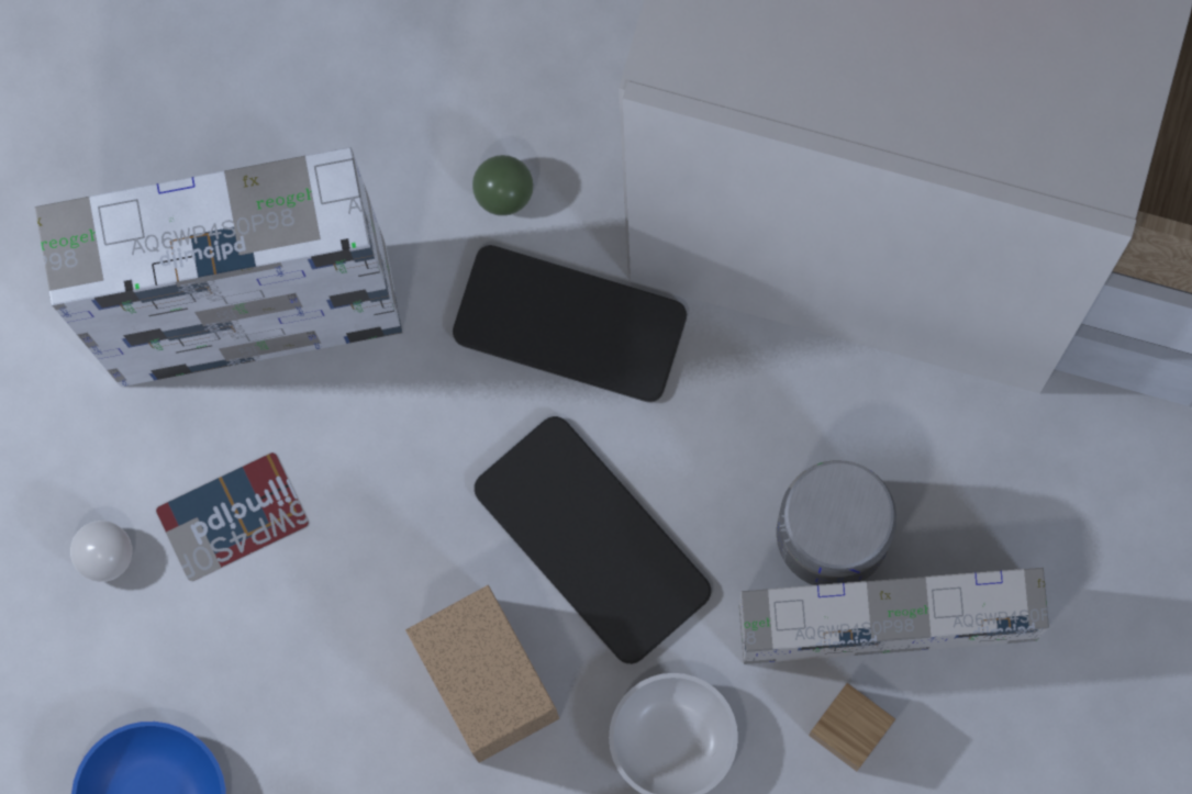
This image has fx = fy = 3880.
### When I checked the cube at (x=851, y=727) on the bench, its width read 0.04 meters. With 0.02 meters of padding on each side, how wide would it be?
0.08 meters

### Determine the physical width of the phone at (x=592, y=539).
Roughly 0.08 meters

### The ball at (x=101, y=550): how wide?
Roughly 0.04 meters

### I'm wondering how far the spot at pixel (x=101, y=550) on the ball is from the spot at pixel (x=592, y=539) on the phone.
Roughly 0.32 meters

